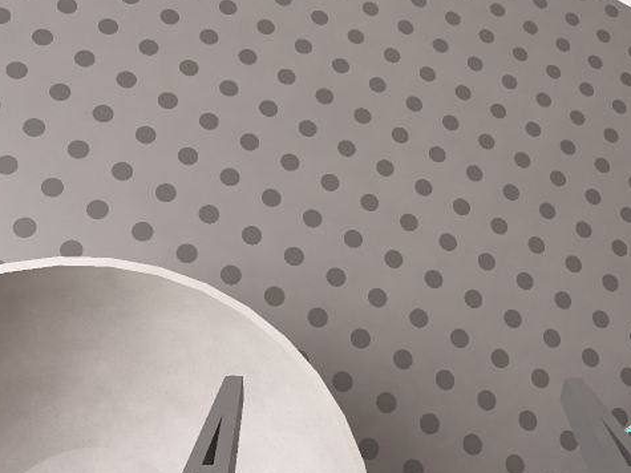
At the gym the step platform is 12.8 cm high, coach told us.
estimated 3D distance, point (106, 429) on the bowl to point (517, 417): 18.2 cm
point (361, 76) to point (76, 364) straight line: 20.6 cm
